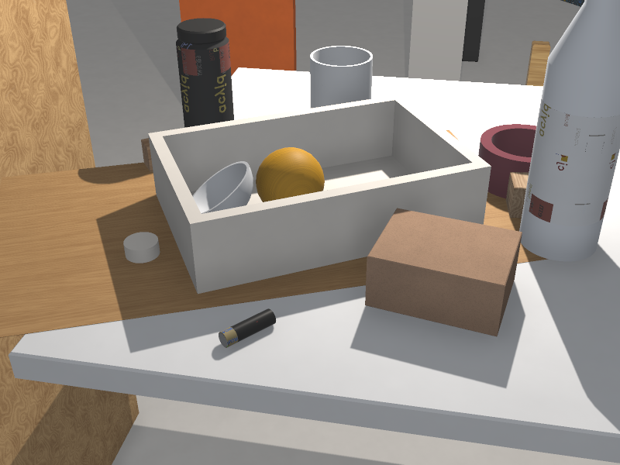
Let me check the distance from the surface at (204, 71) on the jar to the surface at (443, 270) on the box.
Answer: They're about 0.41 meters apart.
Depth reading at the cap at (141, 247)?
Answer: The cap at (141, 247) sits about 0.73 meters away.
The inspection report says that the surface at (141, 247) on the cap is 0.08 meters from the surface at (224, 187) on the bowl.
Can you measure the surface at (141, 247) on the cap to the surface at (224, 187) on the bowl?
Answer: Based on your figure, 0.08 meters.
